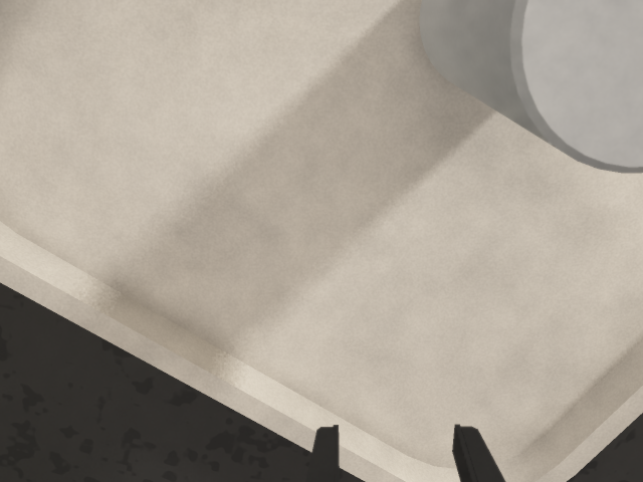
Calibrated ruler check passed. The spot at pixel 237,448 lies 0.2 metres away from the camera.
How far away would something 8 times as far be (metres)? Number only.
1.6
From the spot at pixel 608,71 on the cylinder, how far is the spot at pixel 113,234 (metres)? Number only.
0.136
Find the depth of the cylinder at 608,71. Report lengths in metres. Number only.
0.072
